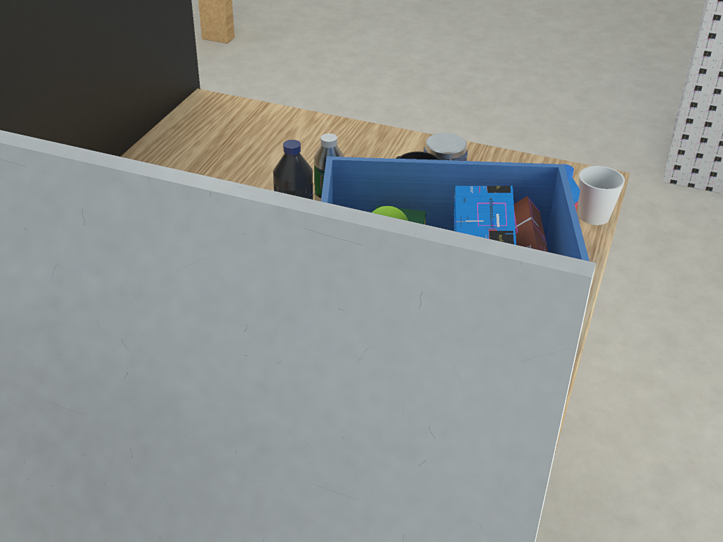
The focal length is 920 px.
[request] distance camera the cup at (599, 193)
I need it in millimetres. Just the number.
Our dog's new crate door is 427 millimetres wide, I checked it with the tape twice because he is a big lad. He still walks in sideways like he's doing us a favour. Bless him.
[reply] 1660
